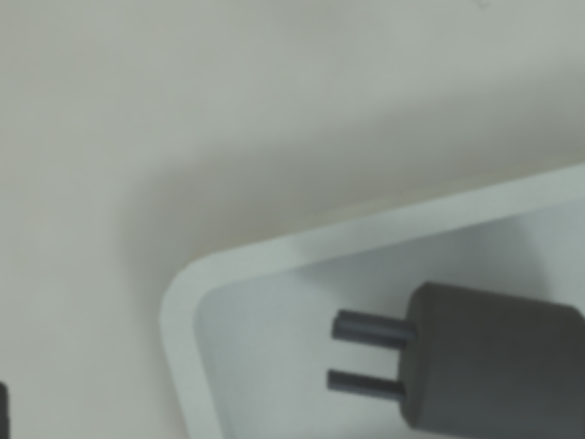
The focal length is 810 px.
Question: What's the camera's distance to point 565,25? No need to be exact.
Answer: 0.17 metres.

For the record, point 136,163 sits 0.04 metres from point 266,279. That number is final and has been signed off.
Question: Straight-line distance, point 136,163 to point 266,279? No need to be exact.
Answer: 0.04 metres.

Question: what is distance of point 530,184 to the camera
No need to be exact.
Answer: 0.17 metres.

